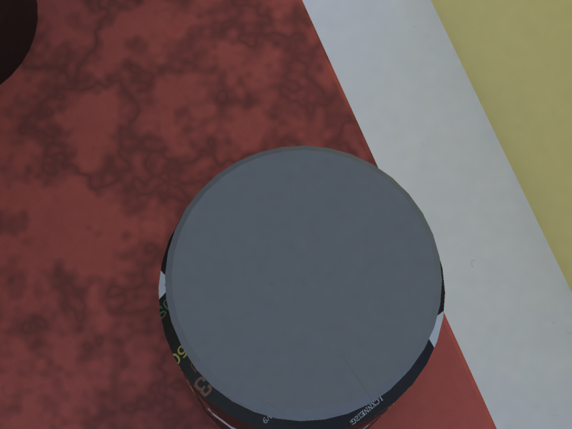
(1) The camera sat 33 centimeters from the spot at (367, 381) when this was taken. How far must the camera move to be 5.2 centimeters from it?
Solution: 27.8 centimeters
